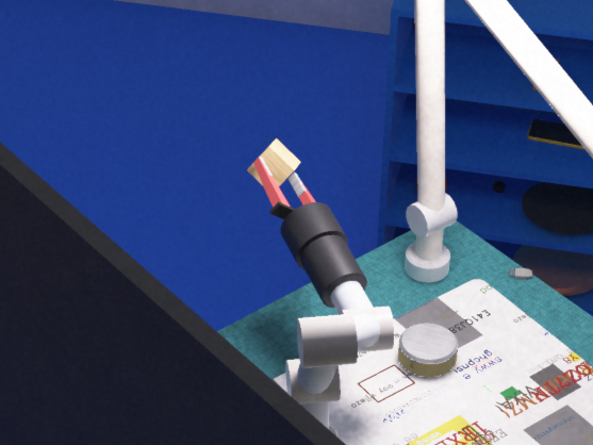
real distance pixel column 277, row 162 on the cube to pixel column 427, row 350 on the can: 0.34 m
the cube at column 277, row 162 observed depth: 2.11 m
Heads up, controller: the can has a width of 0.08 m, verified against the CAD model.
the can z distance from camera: 2.02 m
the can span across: 0.08 m
